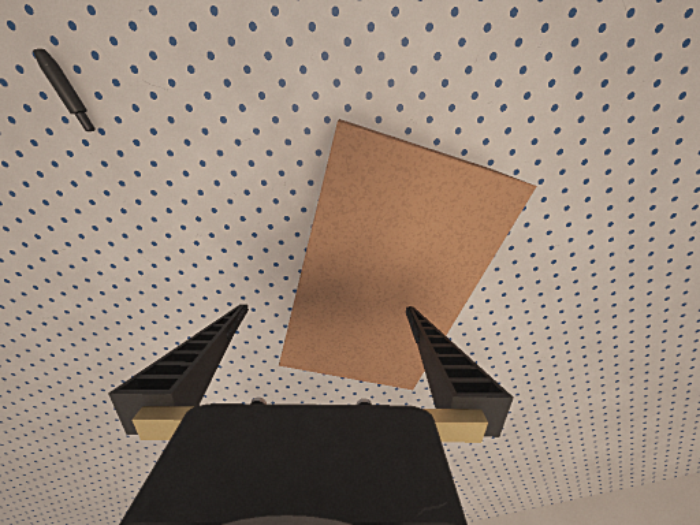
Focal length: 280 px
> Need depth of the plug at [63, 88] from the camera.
Around 0.162 metres
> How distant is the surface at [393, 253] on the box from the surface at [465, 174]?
Around 0.058 metres
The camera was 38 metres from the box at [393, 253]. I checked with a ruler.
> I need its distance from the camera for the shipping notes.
About 0.167 metres, going by the photo. Is 38 metres a typo?
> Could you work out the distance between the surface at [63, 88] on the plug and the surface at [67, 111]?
Around 0.018 metres
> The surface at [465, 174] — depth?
Around 0.145 metres
